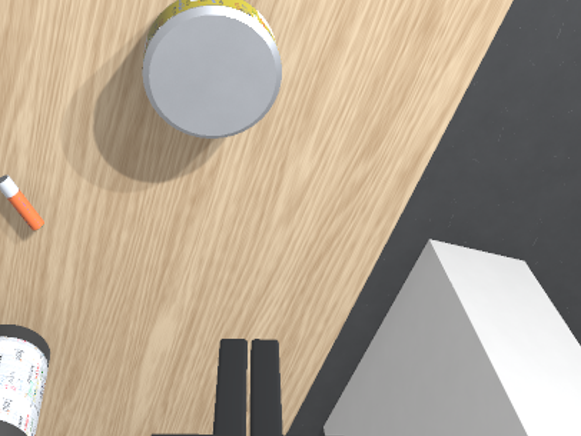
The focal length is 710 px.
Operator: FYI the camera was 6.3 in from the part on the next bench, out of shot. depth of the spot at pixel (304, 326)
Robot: Relative to the camera, the spot at pixel (304, 326) sits at a depth of 23.8 in.
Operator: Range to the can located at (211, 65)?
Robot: The depth of the can located at (211, 65) is 16.8 in.
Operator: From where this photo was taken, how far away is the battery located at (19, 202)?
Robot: The camera is separated from the battery located at (19, 202) by 19.2 in.
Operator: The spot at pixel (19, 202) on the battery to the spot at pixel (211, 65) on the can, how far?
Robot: Measured point to point, the spot at pixel (19, 202) on the battery and the spot at pixel (211, 65) on the can are 6.9 in apart.
